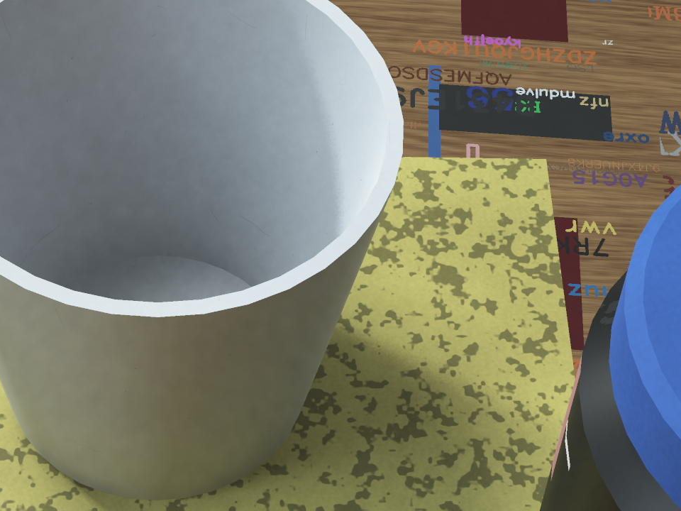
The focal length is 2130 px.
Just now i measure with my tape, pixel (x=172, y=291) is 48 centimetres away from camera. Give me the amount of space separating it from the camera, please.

48 centimetres

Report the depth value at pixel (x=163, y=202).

47.5 centimetres

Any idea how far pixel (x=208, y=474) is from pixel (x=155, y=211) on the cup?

6.6 centimetres

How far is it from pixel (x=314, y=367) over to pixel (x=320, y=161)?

4.3 centimetres

